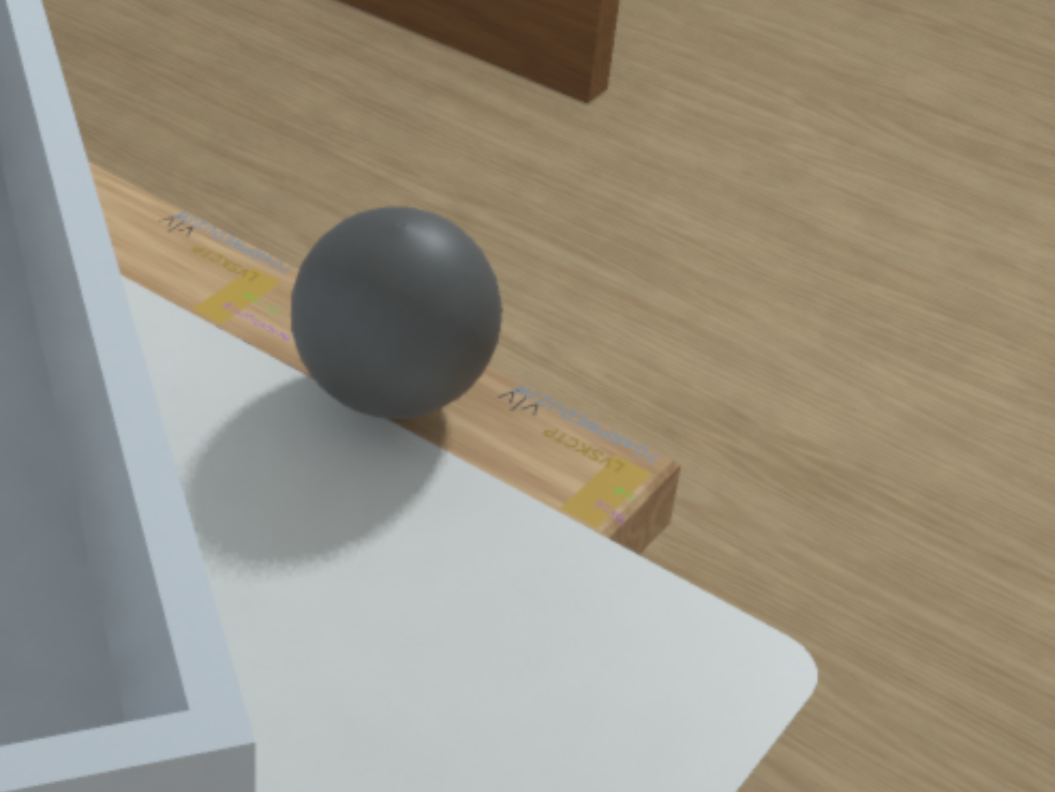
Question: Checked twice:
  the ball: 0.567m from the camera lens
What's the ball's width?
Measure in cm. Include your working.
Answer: Depth = 56.7 cm (from the question)
Edges: (292, 312), (501, 312)
Size in the image = 501 − 292 = 209 px
Focal length ≈ 1850 px
Physical size = depth × size in the image / focal length = 56.7 × 209 / 1850 = 6.4 cm
